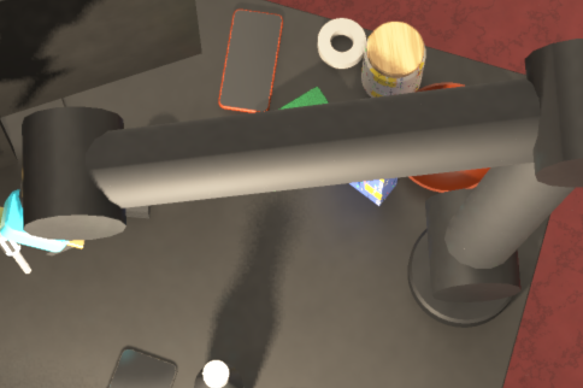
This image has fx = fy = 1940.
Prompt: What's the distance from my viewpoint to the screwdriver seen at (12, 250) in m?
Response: Around 2.28 m

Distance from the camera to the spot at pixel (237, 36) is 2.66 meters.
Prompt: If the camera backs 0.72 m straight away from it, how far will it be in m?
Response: 3.38 m

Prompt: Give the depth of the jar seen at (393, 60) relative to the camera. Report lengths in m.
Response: Around 2.53 m

